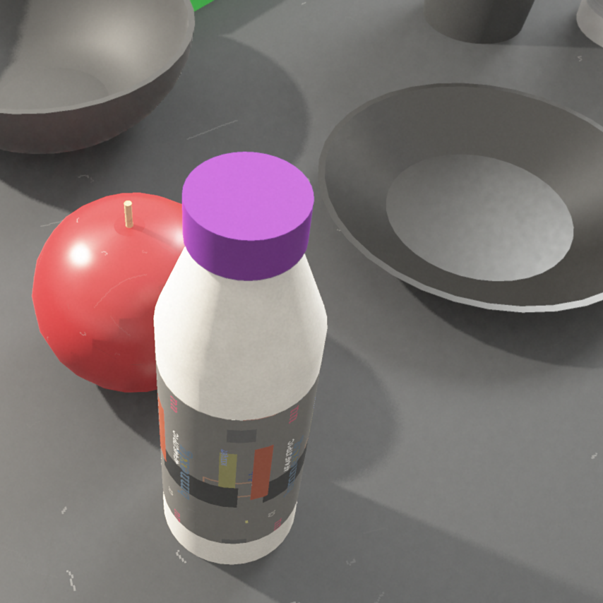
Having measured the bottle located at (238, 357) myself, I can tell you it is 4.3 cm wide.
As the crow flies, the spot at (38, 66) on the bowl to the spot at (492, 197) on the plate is 24.1 cm.
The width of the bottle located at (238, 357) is 4.3 cm.
